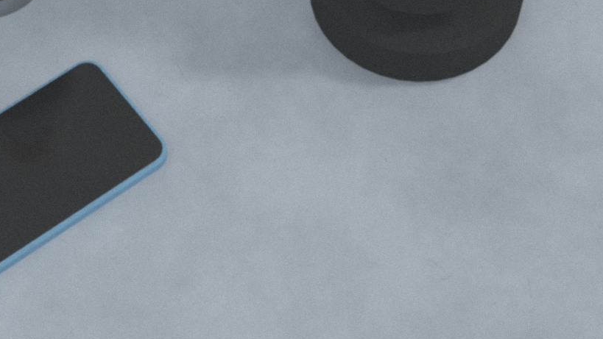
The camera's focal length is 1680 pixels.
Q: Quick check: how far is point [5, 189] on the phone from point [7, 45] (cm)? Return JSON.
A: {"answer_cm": 8.7}
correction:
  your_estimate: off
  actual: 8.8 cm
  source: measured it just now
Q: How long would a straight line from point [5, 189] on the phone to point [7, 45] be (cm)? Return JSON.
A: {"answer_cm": 8.8}
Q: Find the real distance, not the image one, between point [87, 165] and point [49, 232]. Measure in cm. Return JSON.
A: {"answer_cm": 4}
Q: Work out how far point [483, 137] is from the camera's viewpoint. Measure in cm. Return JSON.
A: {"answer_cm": 84.9}
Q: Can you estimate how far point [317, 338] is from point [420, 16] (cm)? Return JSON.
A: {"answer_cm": 17}
